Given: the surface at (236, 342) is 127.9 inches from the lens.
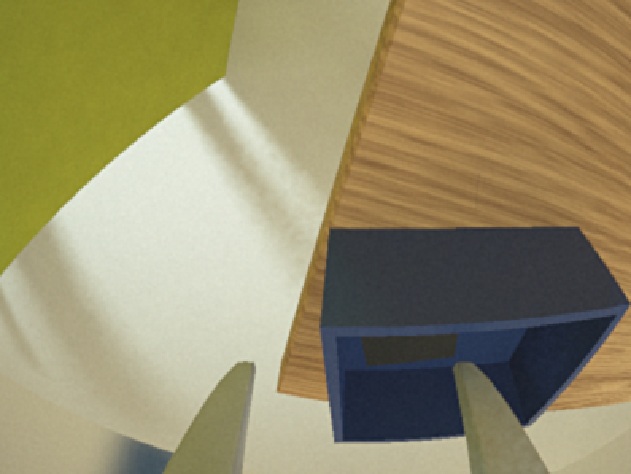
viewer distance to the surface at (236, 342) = 127.9 inches
